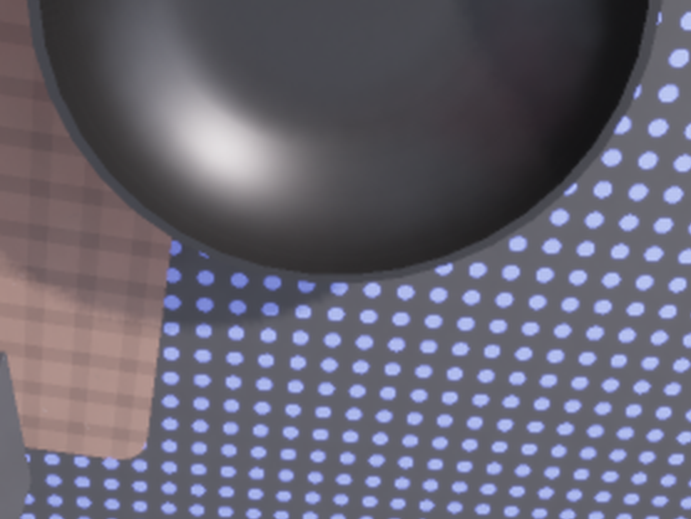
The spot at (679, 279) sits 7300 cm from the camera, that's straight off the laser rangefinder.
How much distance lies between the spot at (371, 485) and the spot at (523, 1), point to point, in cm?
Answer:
19.5 cm
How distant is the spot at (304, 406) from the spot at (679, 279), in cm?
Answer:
13.4 cm
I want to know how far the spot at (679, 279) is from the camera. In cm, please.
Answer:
7300 cm can't be right. It looks like about 37.5 cm.
